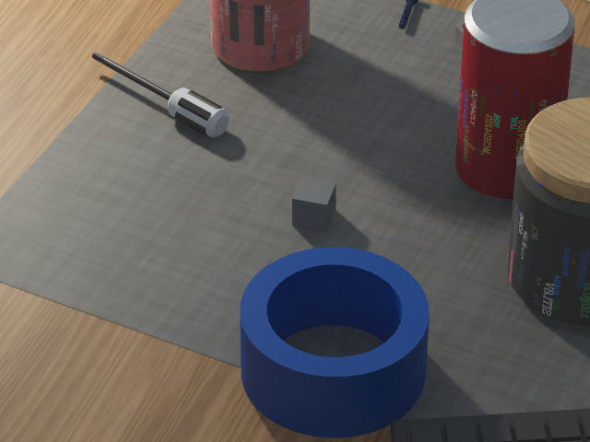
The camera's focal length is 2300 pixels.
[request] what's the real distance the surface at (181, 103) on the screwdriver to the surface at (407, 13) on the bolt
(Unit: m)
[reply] 0.19 m
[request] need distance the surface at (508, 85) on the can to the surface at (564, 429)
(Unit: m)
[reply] 0.22 m
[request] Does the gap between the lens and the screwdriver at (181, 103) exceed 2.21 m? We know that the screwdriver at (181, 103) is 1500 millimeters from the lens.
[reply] no
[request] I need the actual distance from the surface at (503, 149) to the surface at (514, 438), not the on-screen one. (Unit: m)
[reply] 0.22 m
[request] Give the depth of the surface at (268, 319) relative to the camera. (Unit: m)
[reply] 1.33 m
